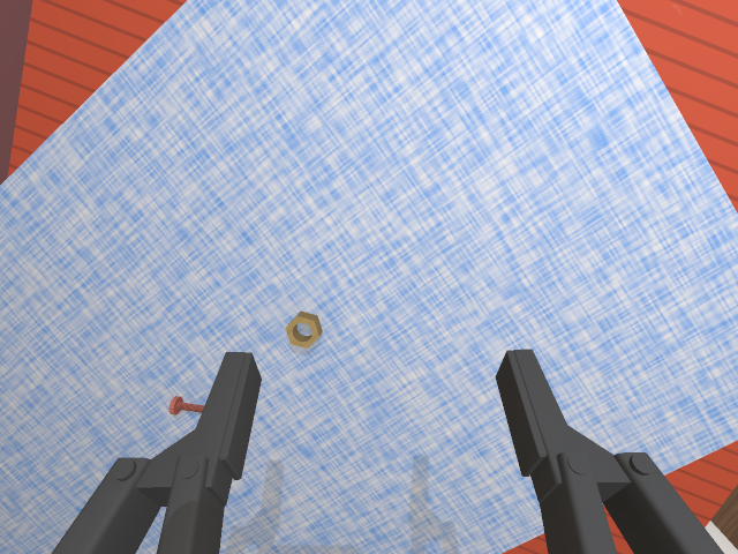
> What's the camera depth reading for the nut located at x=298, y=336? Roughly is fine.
0.25 metres.
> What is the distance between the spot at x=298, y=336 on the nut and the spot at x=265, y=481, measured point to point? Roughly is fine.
0.12 metres.
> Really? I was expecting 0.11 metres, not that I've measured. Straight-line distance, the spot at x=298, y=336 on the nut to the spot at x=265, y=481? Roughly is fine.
0.12 metres.
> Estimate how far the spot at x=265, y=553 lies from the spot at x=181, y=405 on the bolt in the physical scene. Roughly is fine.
0.14 metres.
